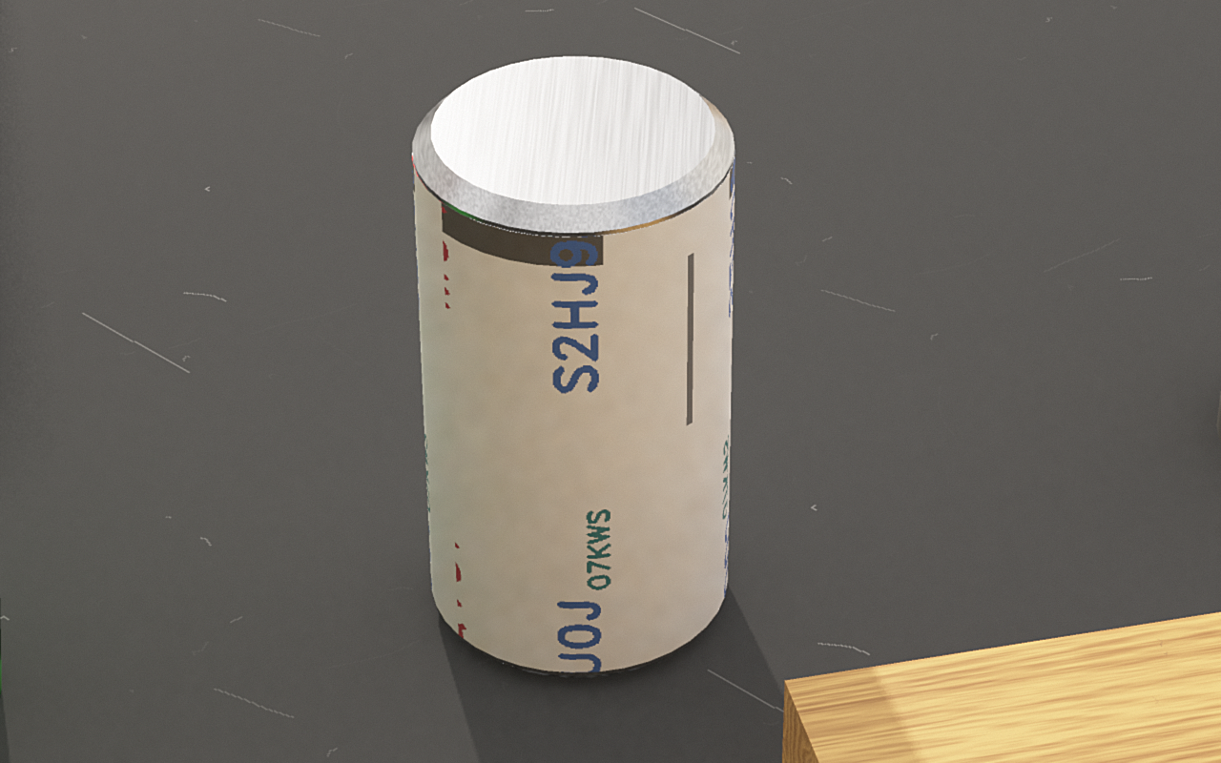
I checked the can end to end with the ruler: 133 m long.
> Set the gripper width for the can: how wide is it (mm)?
65 mm
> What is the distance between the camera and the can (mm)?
708 mm
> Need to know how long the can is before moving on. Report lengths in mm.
I think there's been a mix-up: it looks like 133 mm, not 133 m.
